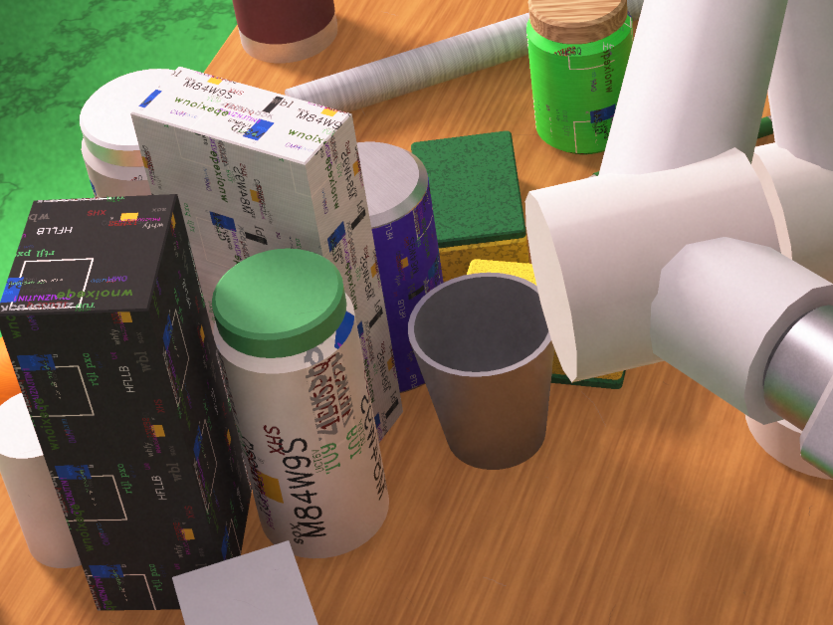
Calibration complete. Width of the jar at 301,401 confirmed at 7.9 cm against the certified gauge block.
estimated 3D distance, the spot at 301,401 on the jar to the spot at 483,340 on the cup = 19.1 cm
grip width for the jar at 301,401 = 7.9 cm
